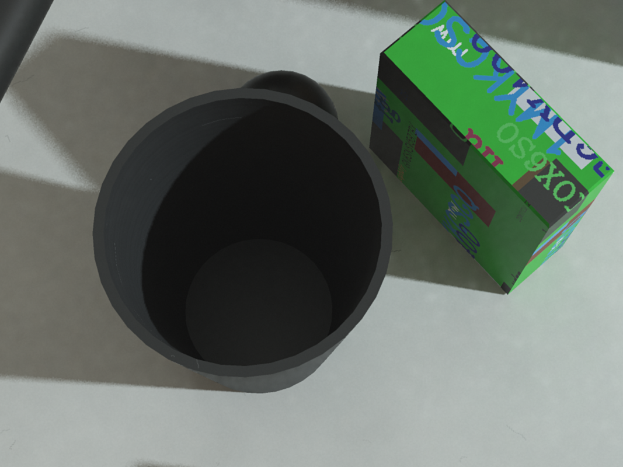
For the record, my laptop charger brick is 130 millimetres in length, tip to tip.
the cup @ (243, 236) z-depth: 465 millimetres.
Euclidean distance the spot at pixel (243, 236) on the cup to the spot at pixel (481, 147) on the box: 109 millimetres.
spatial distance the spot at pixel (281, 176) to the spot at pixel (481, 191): 62 millimetres.
